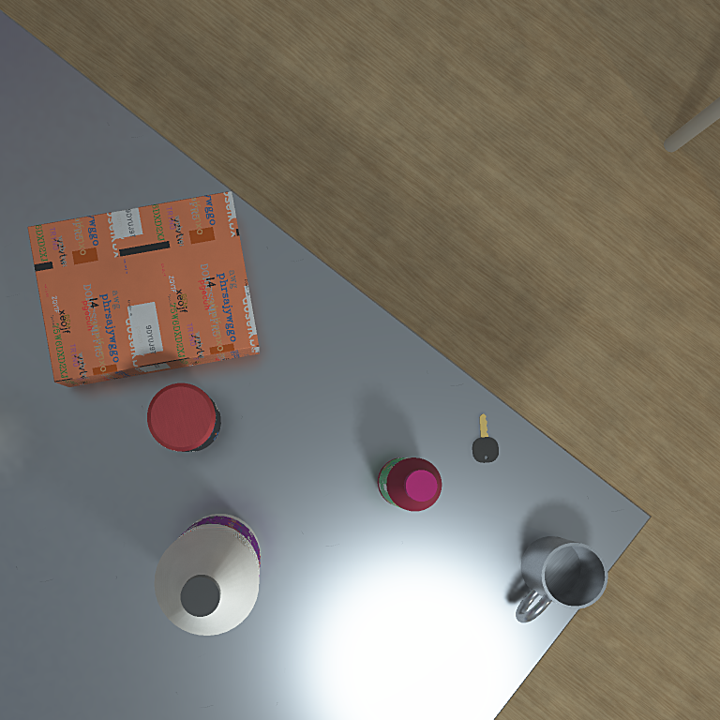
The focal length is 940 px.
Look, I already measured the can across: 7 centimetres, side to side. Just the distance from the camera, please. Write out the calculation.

Real size = 7.0 cm, as given
Endpoints: (147, 417), (220, 417)
Size in pixels = 220 - 147 = 73 px
Depth = focal length × real size / size in pixels = 940 × 7.0 / 73 = 90.1 cm
